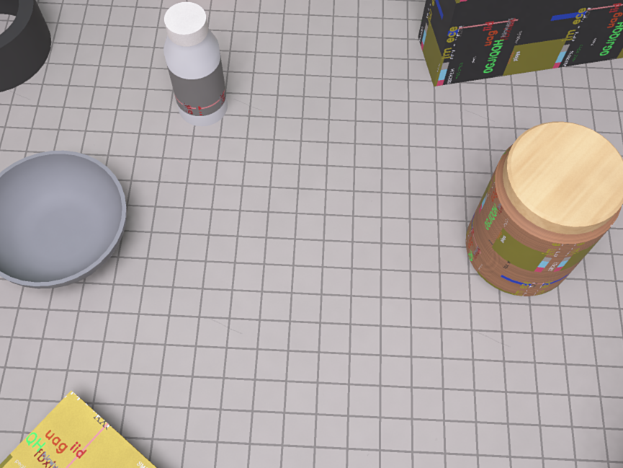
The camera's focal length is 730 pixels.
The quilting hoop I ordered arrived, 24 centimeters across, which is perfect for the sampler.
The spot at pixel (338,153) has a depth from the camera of 61 centimeters.
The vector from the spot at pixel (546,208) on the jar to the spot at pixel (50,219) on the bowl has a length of 37 centimeters.
